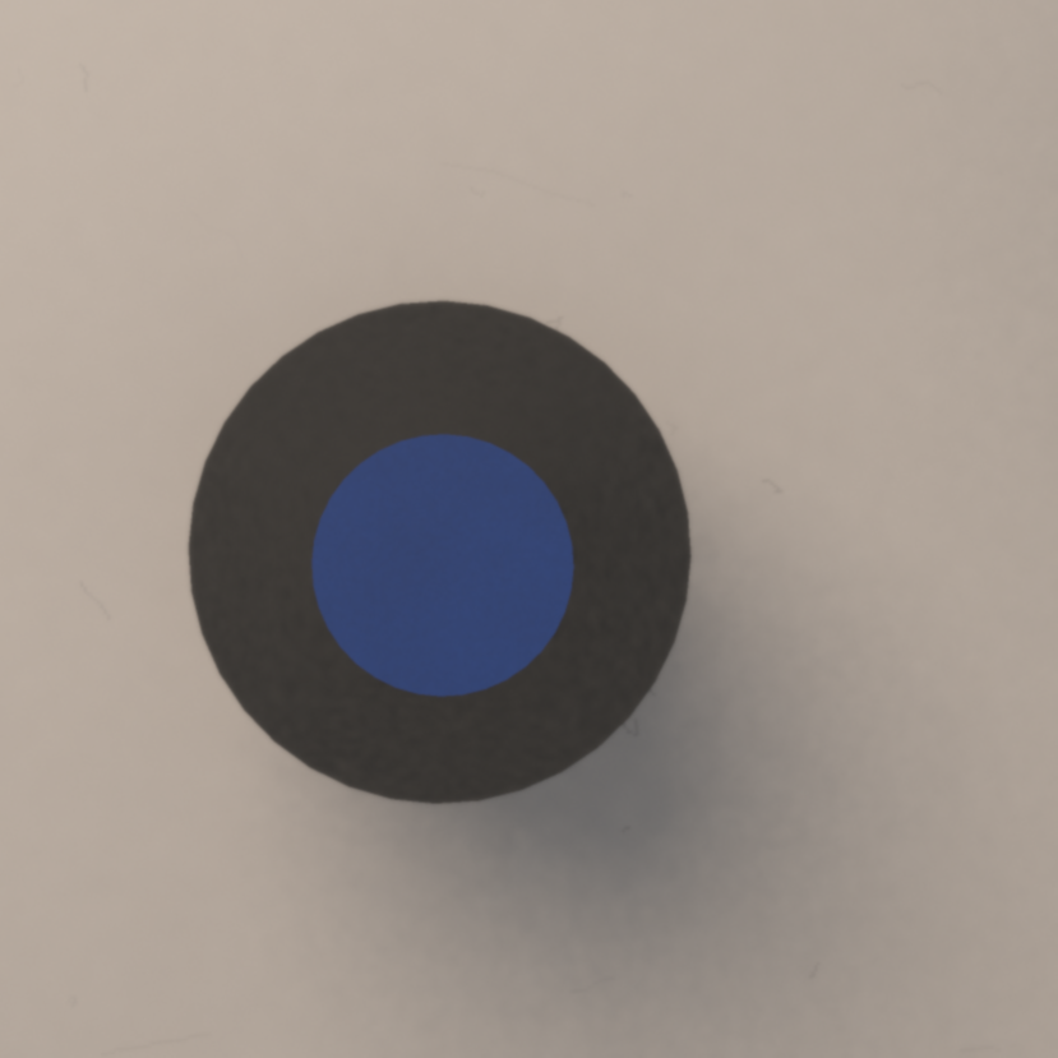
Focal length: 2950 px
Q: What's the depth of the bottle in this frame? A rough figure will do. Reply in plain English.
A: The distance between the lens and the bottle is 34 cm.
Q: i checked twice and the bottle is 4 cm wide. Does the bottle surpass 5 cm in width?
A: nope
